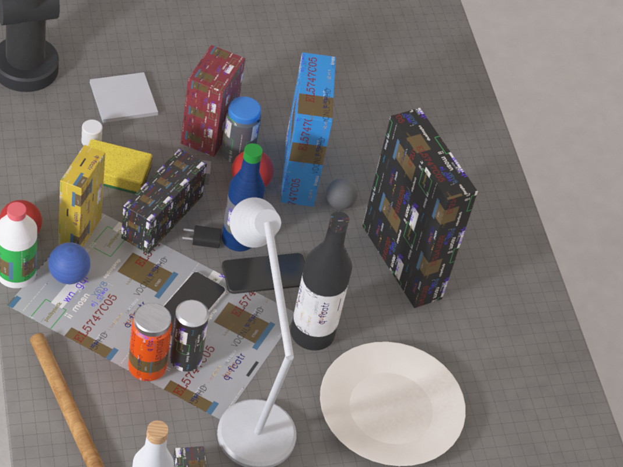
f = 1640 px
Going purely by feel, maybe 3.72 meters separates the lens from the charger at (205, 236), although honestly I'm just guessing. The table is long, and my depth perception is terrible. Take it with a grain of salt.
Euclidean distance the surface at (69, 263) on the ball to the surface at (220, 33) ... 0.69 meters
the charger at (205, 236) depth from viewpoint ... 2.85 meters
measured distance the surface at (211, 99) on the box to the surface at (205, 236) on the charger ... 0.24 meters
